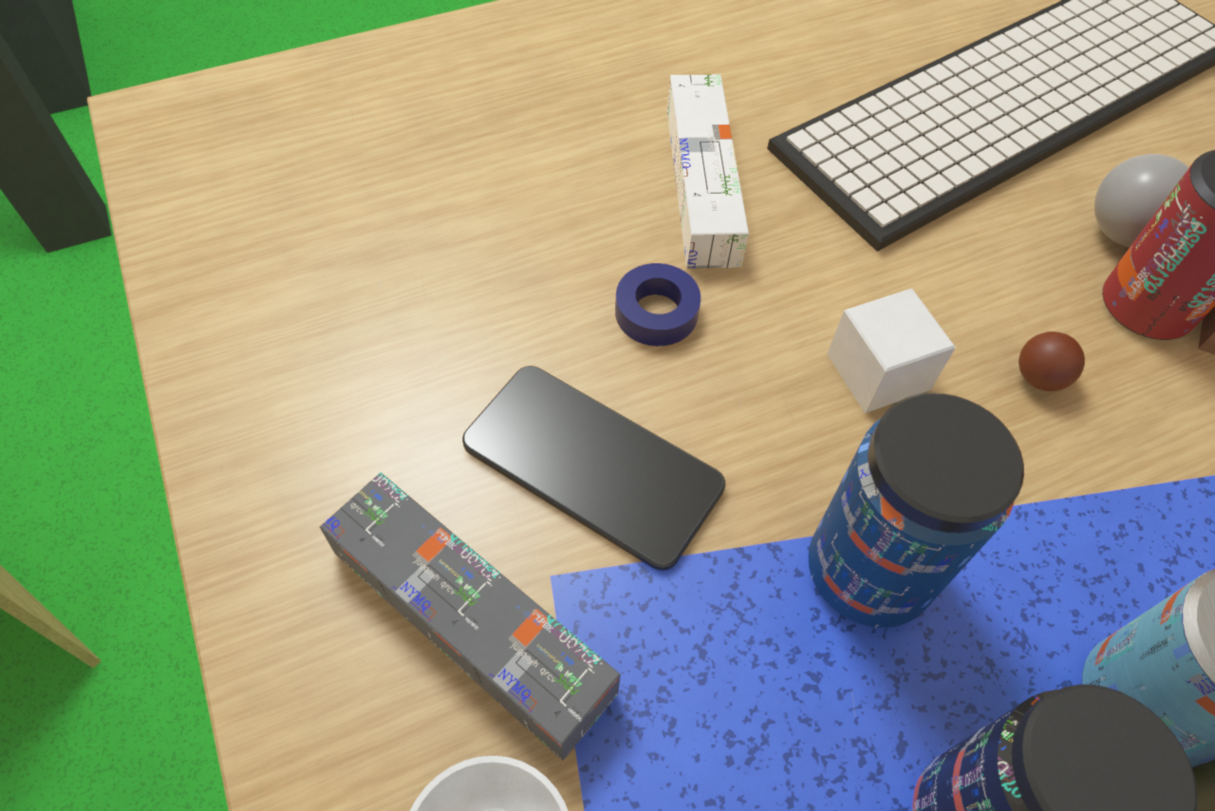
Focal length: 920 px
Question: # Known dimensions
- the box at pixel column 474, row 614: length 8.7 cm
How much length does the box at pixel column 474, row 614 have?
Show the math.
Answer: True size = 8.7 cm (as stated)
So the length is 8.7 cm.
